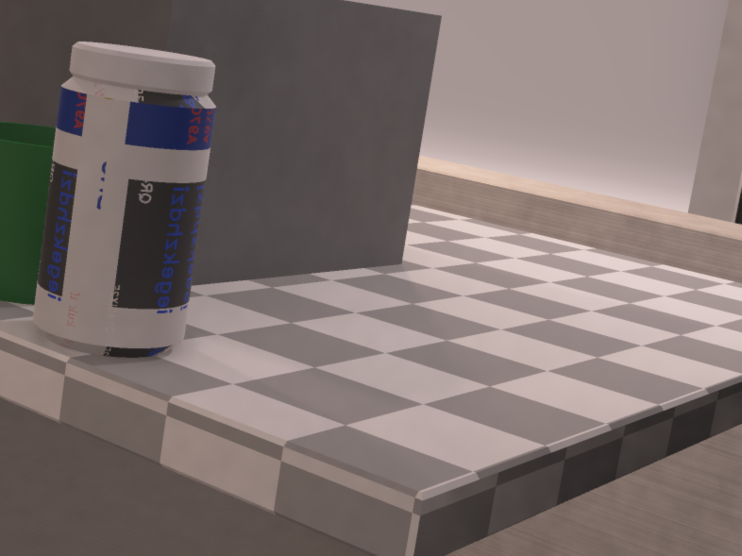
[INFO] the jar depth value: 59.4 centimeters
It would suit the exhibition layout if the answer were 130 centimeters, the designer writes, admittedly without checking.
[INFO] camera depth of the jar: 59.4 centimeters
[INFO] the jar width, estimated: 6.8 centimeters
